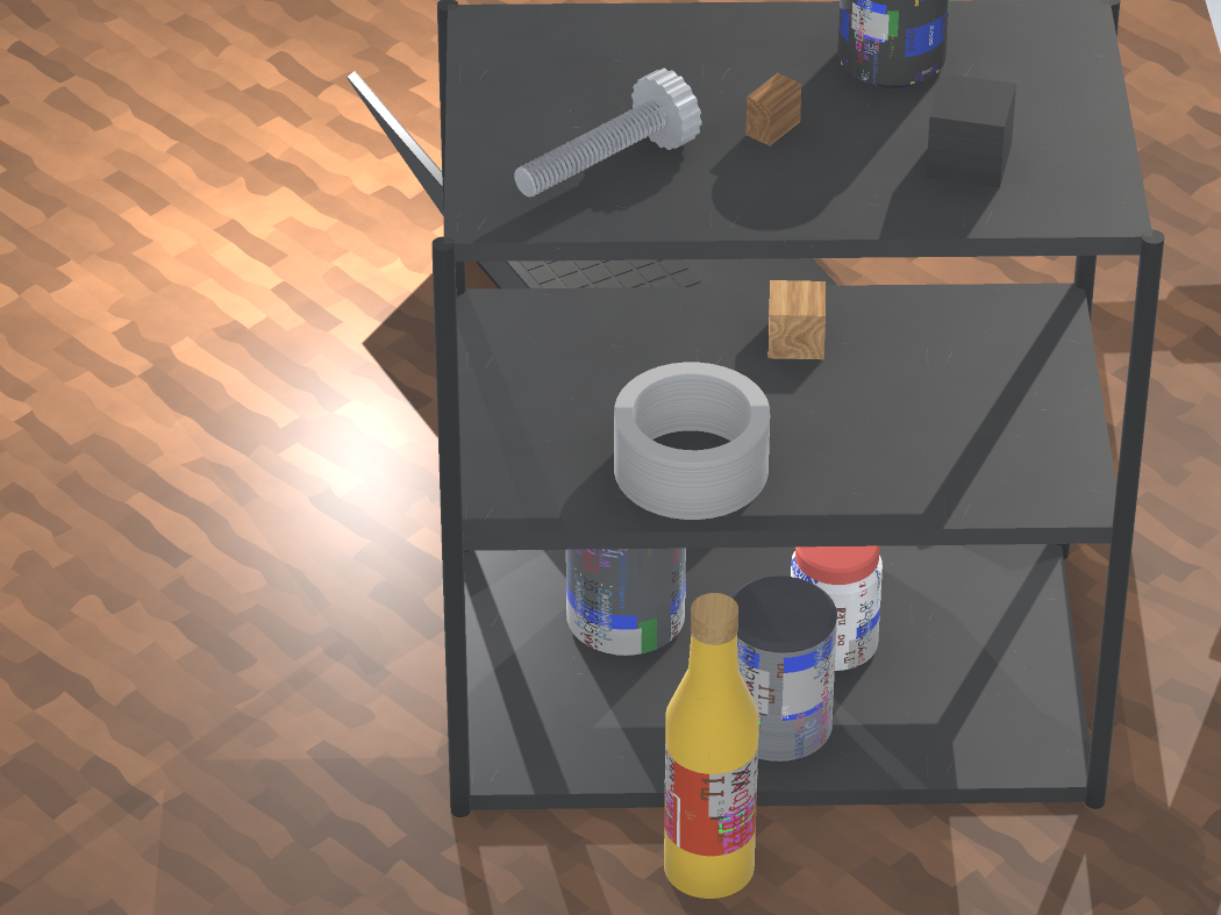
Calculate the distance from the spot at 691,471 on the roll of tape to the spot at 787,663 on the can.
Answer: 0.6 feet
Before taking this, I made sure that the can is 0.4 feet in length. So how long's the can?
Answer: 0.4 feet
